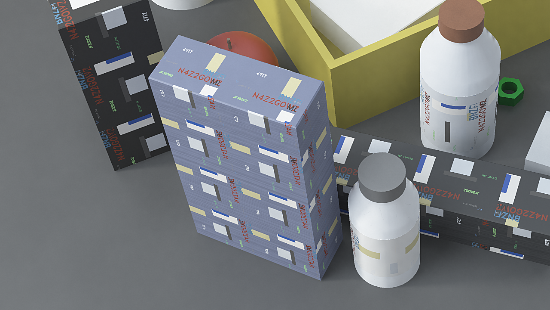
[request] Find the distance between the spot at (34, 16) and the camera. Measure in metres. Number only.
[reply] 0.965
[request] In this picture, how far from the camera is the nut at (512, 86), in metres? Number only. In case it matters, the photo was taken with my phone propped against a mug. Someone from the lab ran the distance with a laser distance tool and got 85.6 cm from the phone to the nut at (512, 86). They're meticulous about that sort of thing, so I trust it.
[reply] 0.856
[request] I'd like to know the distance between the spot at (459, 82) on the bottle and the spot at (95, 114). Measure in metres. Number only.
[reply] 0.258
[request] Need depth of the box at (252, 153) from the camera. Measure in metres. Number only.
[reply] 0.685
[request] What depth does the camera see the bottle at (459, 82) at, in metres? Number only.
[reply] 0.751
